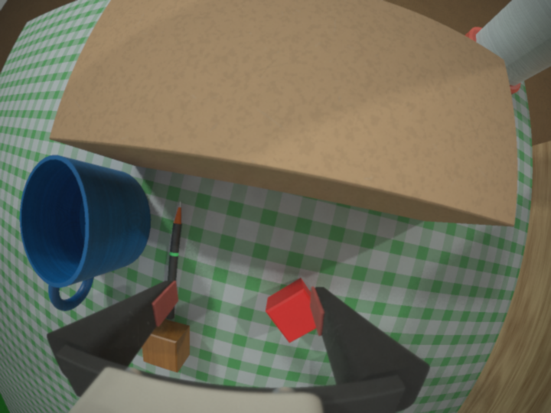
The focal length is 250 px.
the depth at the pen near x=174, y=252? 178 mm
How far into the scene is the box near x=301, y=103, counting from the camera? 87 mm
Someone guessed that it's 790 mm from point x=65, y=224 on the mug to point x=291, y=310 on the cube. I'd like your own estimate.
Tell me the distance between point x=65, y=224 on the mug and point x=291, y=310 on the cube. 207 mm
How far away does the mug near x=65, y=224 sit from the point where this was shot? 164 mm
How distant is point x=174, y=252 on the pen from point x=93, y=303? 122 mm
